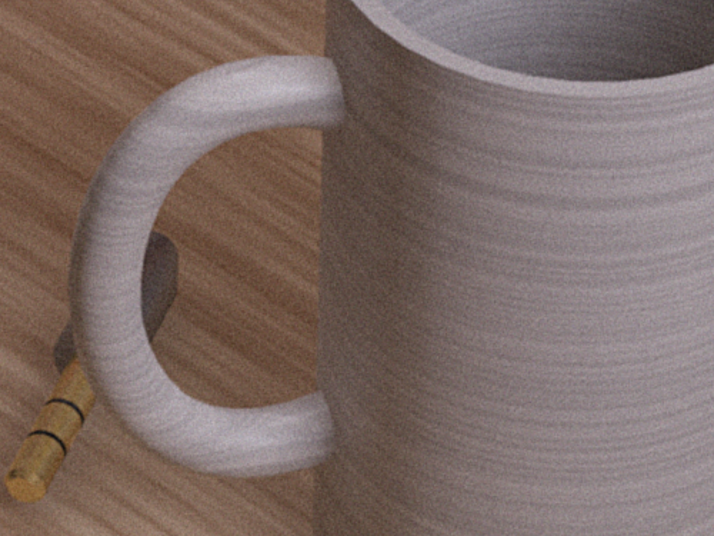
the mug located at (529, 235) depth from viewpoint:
725 mm.
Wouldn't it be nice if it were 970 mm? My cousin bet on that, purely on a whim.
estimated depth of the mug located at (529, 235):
725 mm.
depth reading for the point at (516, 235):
725 mm.
